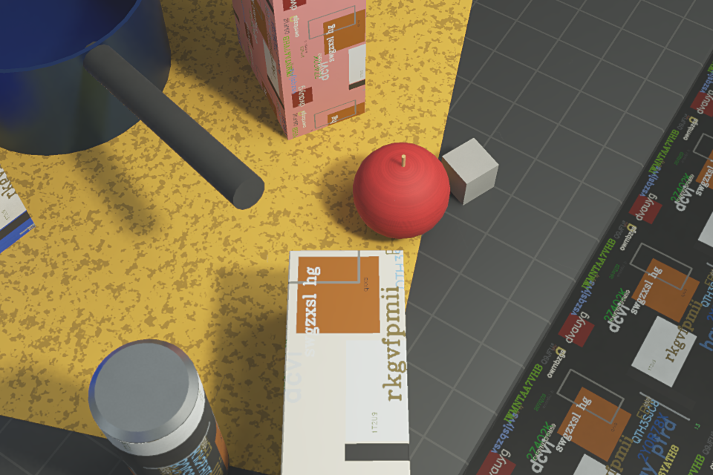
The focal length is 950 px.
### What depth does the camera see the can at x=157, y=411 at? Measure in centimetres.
Around 44.9 cm

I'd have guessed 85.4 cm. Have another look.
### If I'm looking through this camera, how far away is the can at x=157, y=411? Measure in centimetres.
Around 44.9 cm

